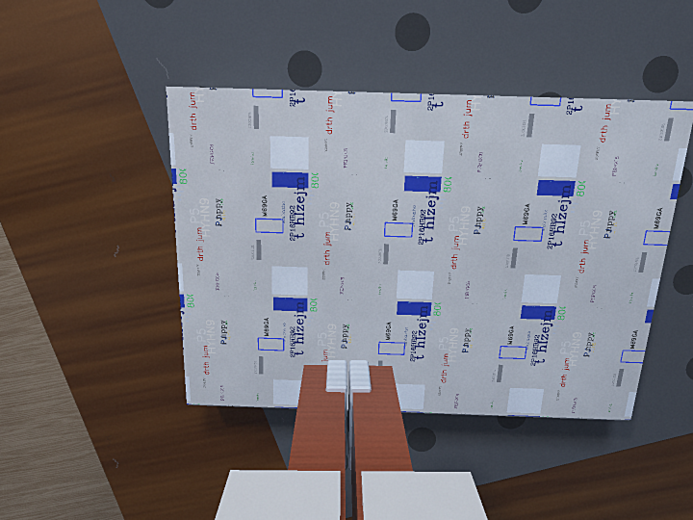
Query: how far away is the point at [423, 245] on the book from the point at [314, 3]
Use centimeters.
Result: Roughly 10.9 cm.
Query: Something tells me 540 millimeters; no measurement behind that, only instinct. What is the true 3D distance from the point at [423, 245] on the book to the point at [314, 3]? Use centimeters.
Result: 10.9 cm or so.
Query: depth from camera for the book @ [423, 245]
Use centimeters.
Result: It's about 20.3 cm away.
